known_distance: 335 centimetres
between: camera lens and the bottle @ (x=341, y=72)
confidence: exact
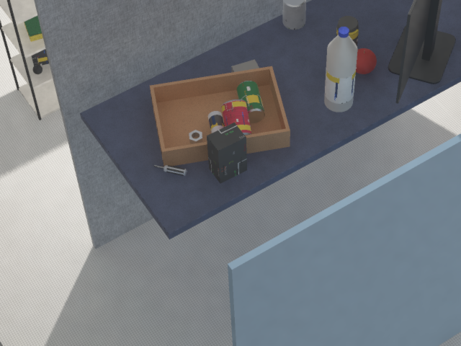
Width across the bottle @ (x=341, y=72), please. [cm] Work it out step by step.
Distance ≈ 335.0 cm, as given
Edges: (326, 68), (355, 70)
Span in pixels = √((355 − 326)² + (70 − 68)²) = 29 px
Focal length ≈ 1110 px
Actual span = distance × span in pixels / focal length = 335.0 × 29 / 1110 = 8.8 cm
